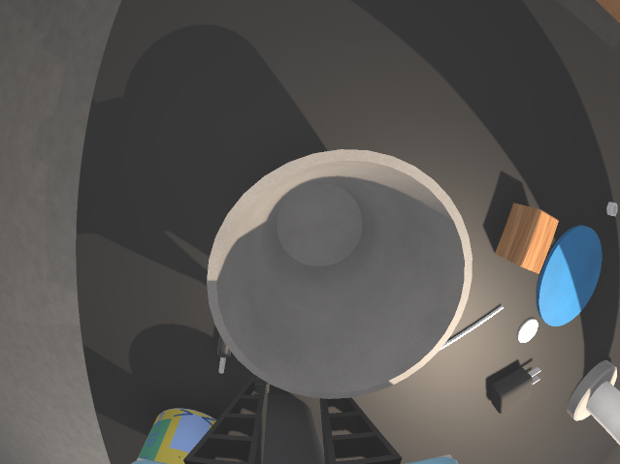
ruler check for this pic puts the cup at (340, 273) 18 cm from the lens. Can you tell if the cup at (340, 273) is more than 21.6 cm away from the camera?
No.
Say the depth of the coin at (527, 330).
22.1 cm.
